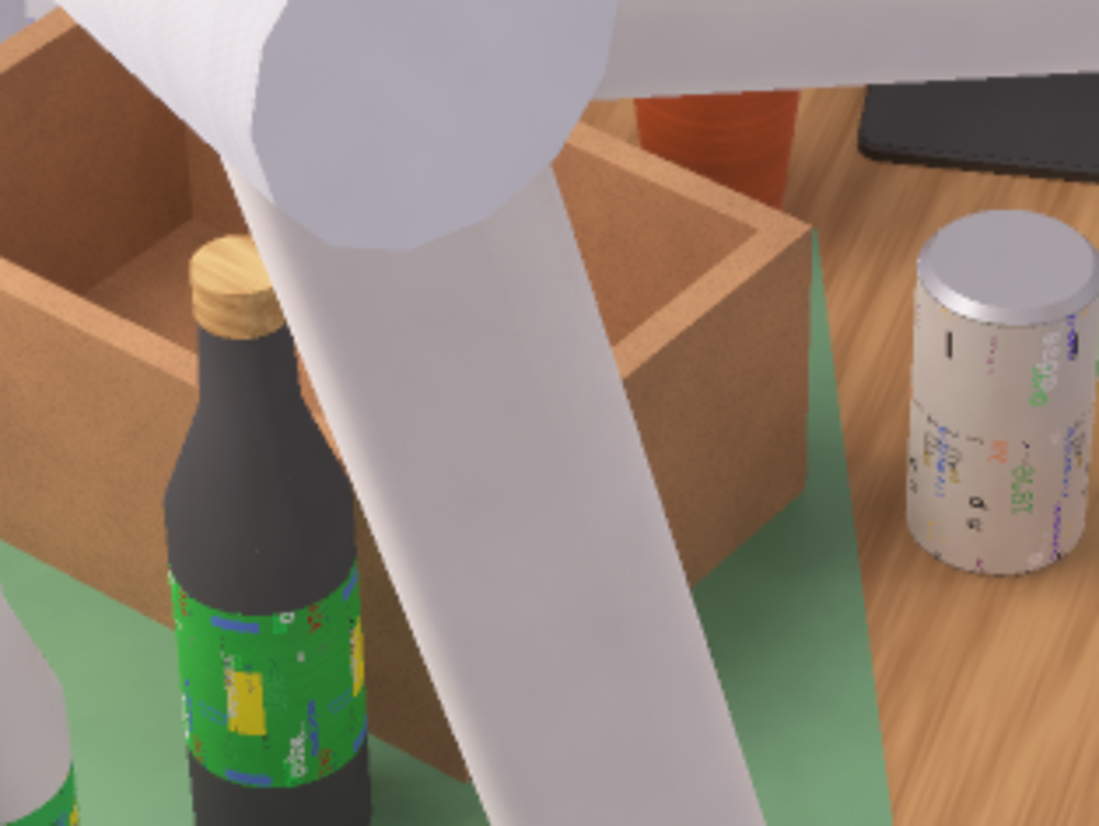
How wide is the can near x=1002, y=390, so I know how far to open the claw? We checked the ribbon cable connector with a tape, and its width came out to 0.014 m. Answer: Around 0.07 m, I'd say.
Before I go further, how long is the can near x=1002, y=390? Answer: Roughly 0.13 m.
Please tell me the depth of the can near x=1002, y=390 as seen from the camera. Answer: Around 1.58 m.
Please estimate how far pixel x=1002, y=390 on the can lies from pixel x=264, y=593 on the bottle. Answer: ~0.29 m
